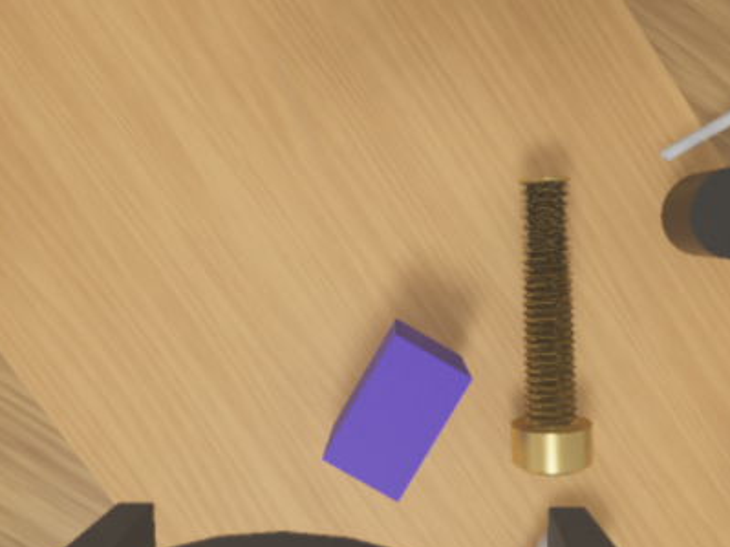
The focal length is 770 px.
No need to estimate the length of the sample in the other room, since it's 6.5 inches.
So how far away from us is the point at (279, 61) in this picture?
11.9 inches

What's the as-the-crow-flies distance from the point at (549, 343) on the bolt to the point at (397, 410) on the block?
2.5 inches

